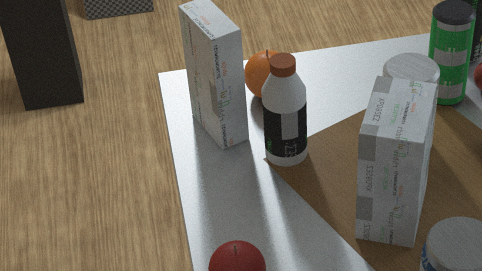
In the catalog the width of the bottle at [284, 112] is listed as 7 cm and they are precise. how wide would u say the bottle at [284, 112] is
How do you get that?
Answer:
True span ≈ 7.0 cm (from the question)
There's nothing to calculate: the width is 7.0 cm.
